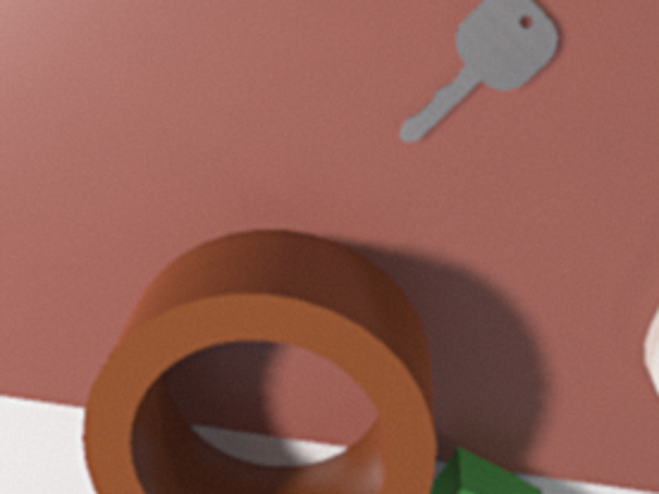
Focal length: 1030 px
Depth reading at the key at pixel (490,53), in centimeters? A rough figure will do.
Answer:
It's about 30 centimetres away.
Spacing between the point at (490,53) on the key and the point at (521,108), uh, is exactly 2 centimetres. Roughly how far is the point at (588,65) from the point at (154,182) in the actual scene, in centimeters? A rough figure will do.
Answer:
Straight line: 14 centimetres.
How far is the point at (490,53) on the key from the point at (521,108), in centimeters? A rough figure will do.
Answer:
I get 2 centimetres.
